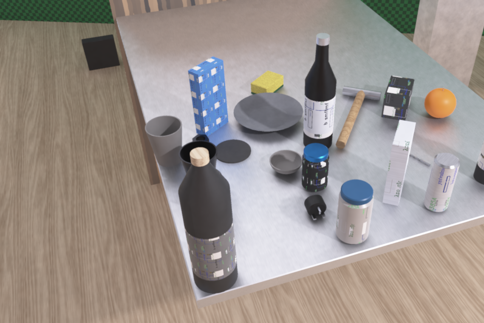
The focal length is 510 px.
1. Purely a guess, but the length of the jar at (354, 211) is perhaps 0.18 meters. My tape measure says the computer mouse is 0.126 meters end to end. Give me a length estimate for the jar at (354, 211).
0.138 meters
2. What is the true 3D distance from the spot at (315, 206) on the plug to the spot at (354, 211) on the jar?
0.129 meters
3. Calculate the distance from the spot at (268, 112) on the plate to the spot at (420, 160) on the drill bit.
0.444 meters
